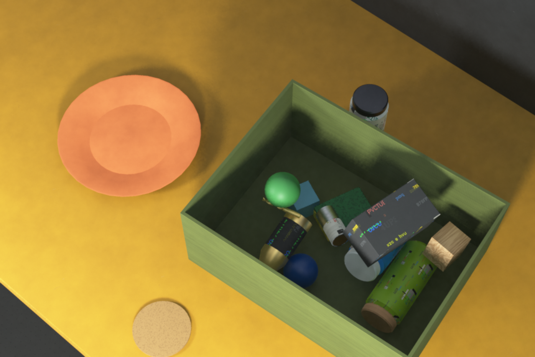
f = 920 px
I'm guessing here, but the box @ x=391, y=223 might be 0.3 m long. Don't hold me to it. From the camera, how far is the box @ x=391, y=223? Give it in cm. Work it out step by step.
Real size ≈ 13.6 cm
Endpoints: (353, 247), (427, 197)
Size in the image = √((427 - 353)² + (247 - 197)²) = 89 px
Depth = focal length · real size / size in the image = 920 · 13.6 / 89 = 140.6 cm
